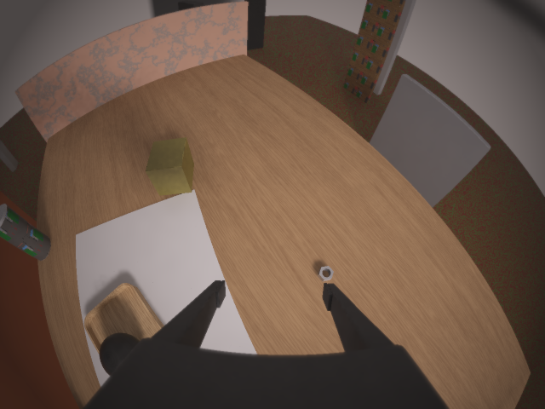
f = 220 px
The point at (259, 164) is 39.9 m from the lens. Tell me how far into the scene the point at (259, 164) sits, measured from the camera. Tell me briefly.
Roughly 39.9 cm. The 39.9 m figure must have the wrong number or unit.
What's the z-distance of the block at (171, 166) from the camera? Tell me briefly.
That's 29.7 cm.
